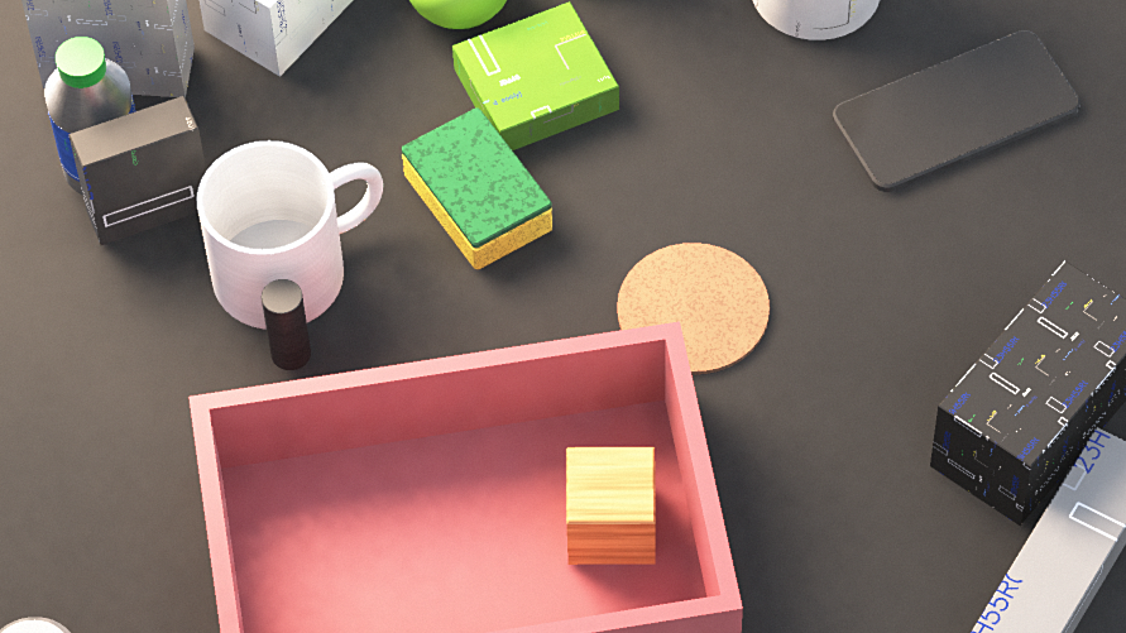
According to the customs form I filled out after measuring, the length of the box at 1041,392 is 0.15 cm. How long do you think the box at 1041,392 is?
0.15 cm can't be right. It looks like about 0.15 m.
